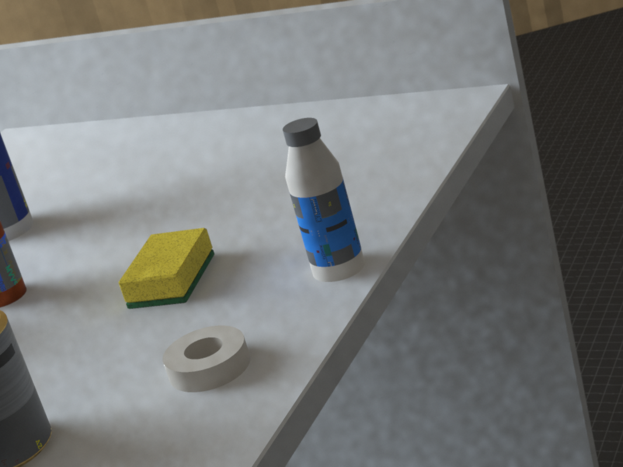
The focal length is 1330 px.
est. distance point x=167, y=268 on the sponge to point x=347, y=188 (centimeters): 22.4
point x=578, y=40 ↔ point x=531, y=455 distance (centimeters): 226.5
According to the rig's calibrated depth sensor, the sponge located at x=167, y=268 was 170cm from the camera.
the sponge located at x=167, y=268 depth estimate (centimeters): 170
